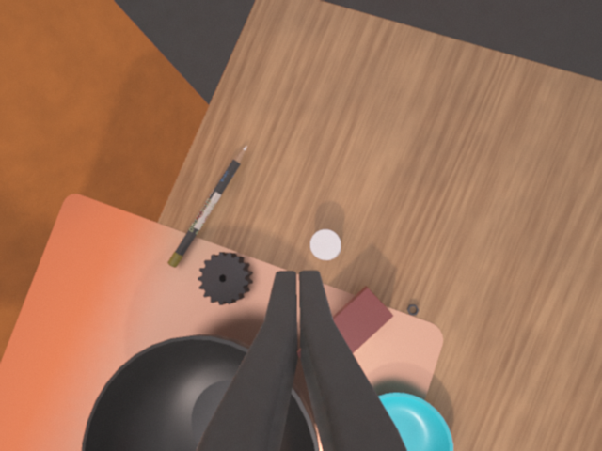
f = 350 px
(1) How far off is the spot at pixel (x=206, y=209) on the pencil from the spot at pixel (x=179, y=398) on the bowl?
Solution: 7.6 inches.
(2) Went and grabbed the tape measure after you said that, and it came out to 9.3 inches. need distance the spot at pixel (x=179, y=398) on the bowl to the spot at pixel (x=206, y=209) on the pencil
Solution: 9.3 inches.
